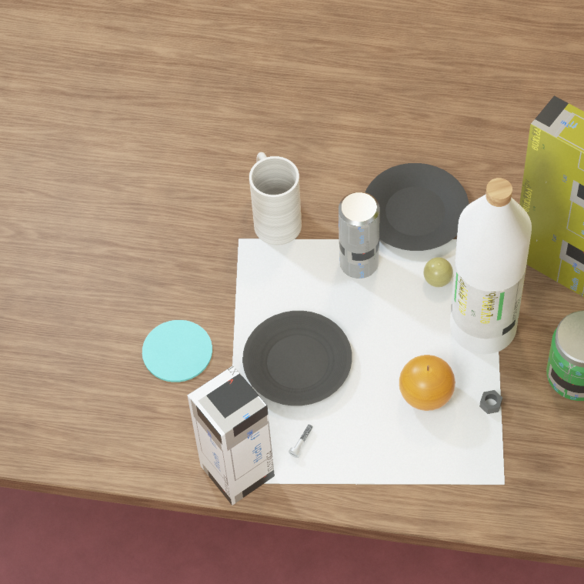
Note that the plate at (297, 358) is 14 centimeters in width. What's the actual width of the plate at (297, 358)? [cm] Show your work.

True span = 14.0 cm (as stated)
No estimate is needed, so the answer is 14.0 cm.
